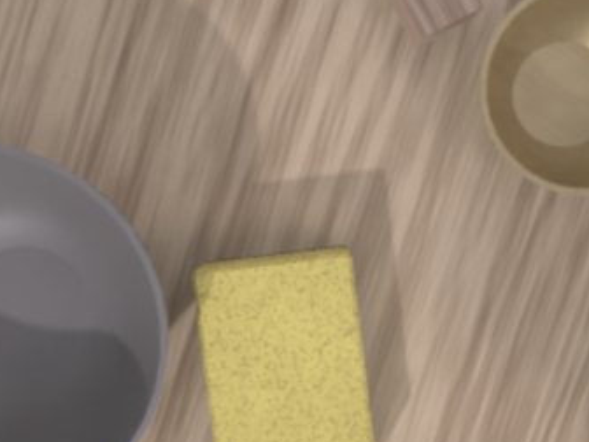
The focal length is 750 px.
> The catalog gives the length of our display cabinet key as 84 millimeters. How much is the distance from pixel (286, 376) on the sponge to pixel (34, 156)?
142 millimeters
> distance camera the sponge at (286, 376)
335 millimeters
